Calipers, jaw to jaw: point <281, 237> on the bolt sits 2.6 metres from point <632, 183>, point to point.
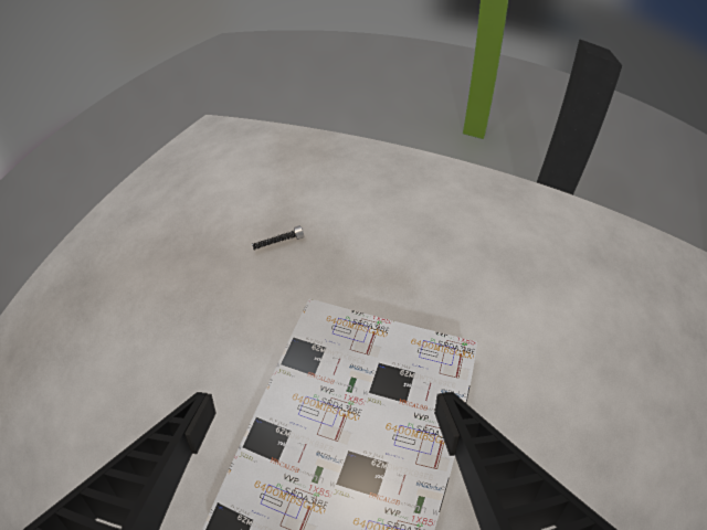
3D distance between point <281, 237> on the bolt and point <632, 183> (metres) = 2.6
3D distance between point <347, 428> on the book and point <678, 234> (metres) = 2.507
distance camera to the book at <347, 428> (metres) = 0.199
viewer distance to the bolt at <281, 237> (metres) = 0.32
